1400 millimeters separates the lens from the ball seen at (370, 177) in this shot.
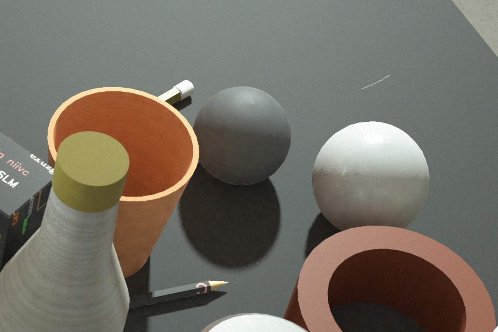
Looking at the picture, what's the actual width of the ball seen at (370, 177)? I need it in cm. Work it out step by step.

Depth ≈ 140.0 cm (given)
Edge pixels: (312, 178), (428, 173)
Size in pixels = sqrt((428 - 312)^2 + (178 - 173)^2) = 116 px
Focal length ≈ 1900 px
True size = depth * size in pixels / focal length = 140.0 * 116 / 1900 = 8.5 cm
